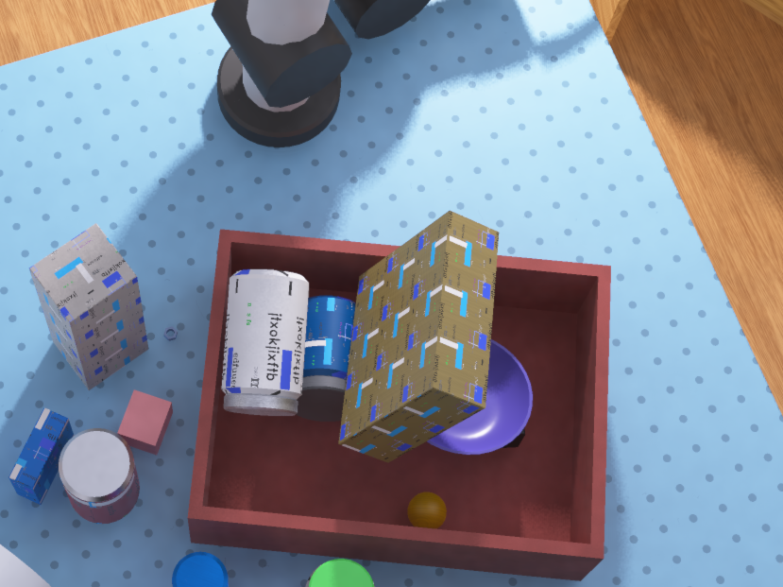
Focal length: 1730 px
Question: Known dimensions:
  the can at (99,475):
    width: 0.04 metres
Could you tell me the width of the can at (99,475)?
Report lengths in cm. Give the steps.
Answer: True size ≈ 4.0 cm (from the question)
There's nothing to calculate: the width is 4.0 cm.
